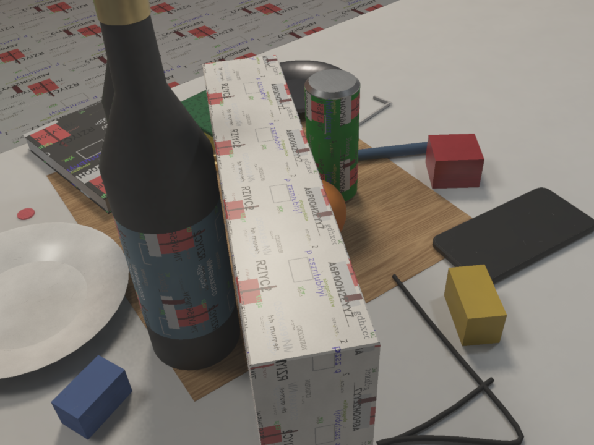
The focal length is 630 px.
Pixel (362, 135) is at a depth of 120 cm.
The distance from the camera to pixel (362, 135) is 120 cm.
